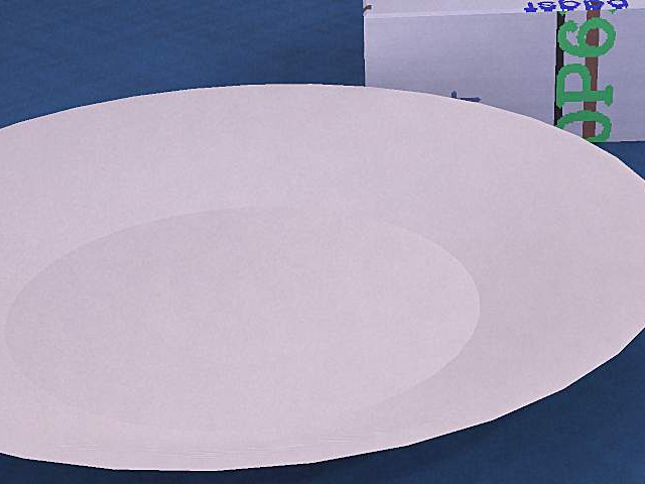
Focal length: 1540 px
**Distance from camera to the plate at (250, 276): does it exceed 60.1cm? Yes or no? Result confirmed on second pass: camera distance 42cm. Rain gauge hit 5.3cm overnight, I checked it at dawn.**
no

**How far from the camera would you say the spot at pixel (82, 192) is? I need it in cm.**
45.8

